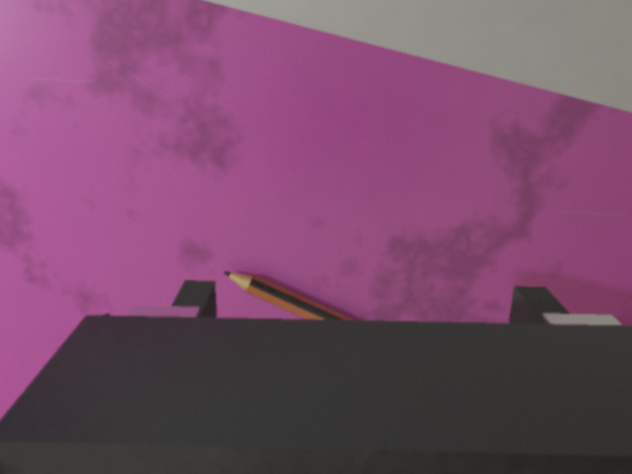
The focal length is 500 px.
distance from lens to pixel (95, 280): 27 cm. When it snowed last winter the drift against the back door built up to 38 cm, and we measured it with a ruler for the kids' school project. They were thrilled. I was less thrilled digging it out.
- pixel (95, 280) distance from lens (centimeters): 27
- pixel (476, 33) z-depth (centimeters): 22
